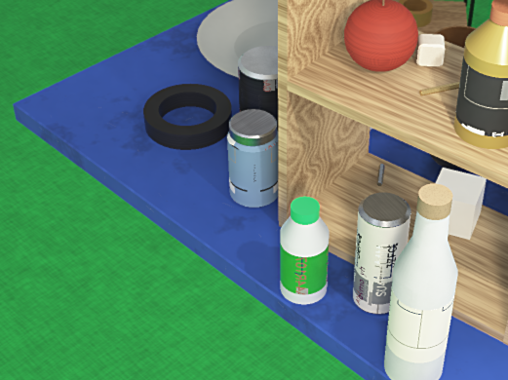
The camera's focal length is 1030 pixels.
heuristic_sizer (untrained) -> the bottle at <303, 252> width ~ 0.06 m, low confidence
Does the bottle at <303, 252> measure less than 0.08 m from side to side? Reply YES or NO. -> YES
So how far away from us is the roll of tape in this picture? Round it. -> 1.31 m
